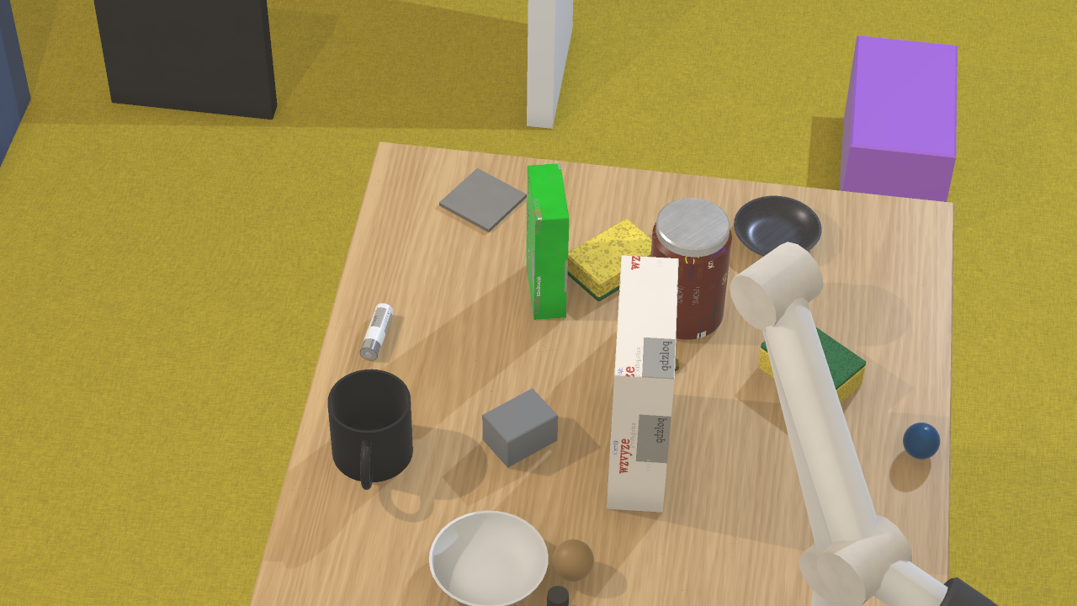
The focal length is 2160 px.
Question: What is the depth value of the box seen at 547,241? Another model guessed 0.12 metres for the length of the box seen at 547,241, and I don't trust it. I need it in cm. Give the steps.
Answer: Physical span ≈ 18.1 cm
Edge pixels: (546, 318), (548, 164)
Apparent span = √((548 − 546)² + (318 − 164)²) = 154 px
Distance = focal length × physical span / apparent span = 2160 × 18.1 / 154 = 253.9 cm
